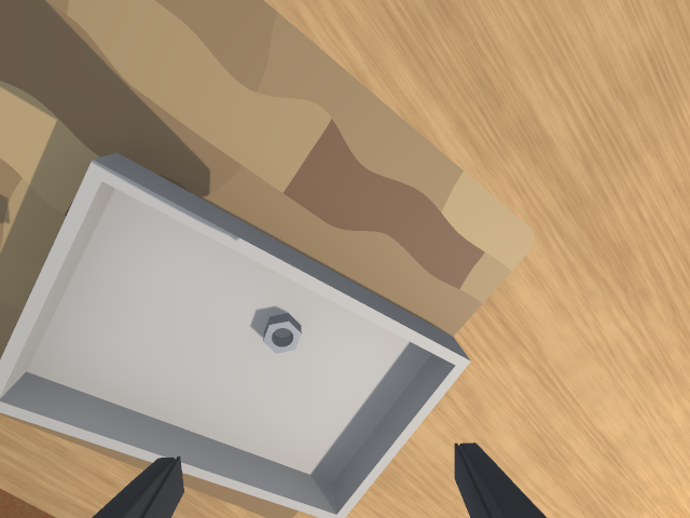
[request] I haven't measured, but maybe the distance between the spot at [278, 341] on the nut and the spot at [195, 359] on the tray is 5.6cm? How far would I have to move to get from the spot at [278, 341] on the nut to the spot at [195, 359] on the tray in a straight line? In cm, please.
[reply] 5.1
